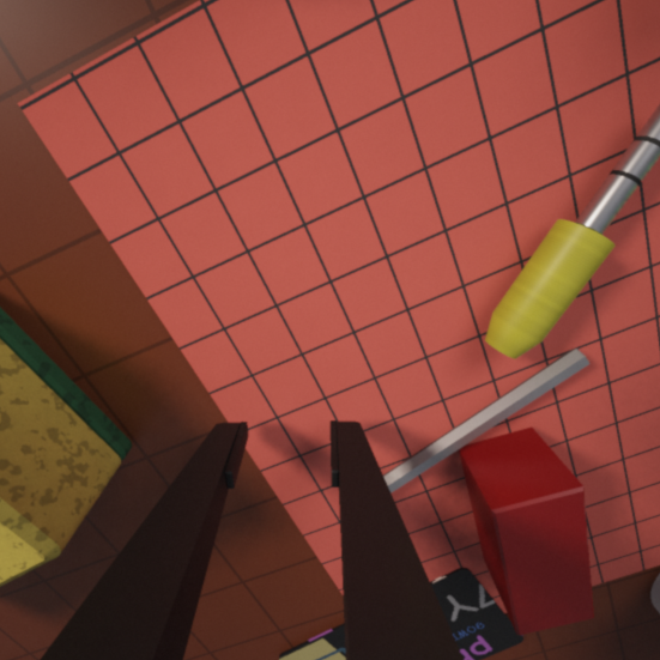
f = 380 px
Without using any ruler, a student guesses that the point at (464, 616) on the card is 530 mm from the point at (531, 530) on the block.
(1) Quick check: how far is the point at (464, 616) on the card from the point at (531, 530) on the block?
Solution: 78 mm
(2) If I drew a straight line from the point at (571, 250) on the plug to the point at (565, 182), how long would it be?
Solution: 19 mm
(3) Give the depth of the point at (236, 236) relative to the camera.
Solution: 92 mm
